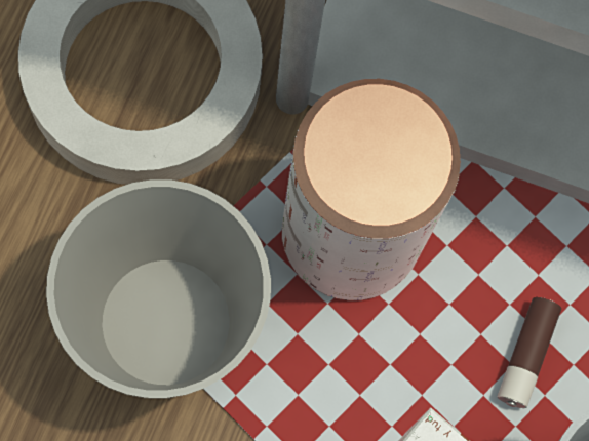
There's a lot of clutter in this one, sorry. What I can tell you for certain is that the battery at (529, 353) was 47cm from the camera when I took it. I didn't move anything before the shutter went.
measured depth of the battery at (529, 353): 47cm
